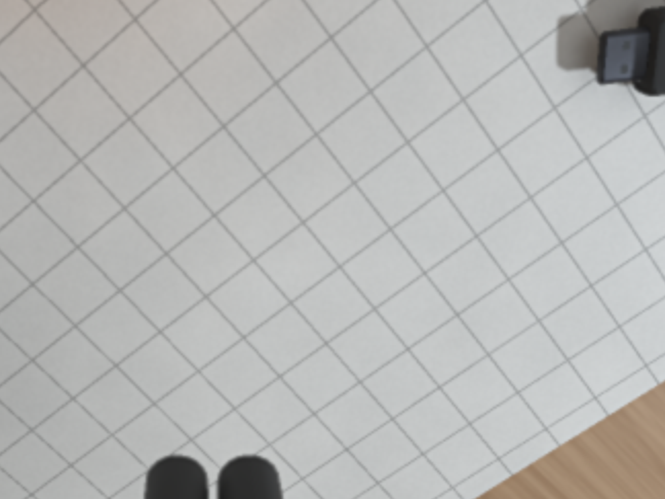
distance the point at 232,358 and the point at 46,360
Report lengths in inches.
1.4 inches.
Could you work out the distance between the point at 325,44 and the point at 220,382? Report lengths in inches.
2.5 inches.
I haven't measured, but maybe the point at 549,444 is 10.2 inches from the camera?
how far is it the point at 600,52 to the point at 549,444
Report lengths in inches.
3 inches.
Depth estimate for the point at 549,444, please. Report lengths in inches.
6.7 inches.
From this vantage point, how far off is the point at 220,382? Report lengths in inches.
6.1 inches.
